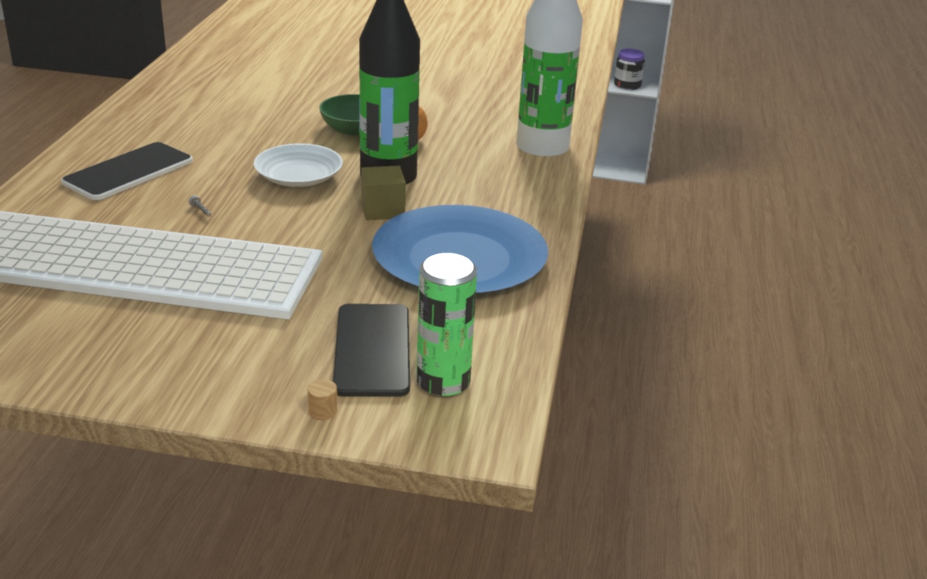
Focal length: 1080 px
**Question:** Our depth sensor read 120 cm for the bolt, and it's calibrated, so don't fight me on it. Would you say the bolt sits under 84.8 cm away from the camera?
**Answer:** no

